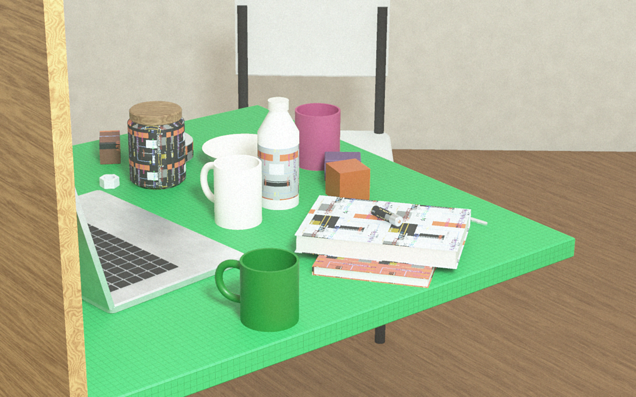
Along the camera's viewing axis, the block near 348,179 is 1.92 metres out.
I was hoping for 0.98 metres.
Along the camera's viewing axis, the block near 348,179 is 1.92 metres out.
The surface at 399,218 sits 1.76 metres from the camera.
